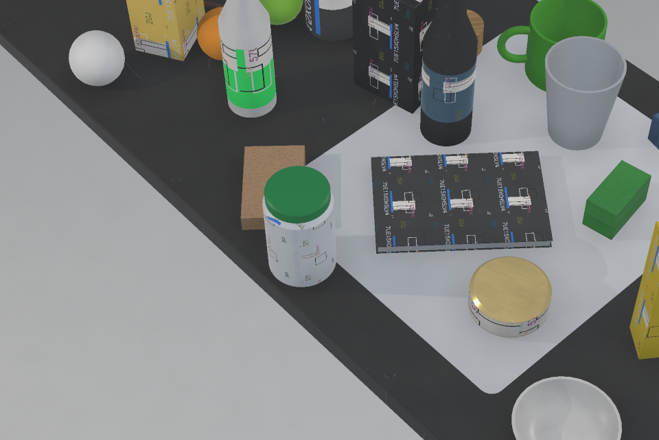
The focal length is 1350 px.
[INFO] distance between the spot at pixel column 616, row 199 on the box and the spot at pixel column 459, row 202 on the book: 0.17 m
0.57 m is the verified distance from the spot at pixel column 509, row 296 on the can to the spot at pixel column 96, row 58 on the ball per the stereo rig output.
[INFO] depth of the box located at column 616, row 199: 1.44 m
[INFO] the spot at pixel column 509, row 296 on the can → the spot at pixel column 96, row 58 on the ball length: 0.57 m
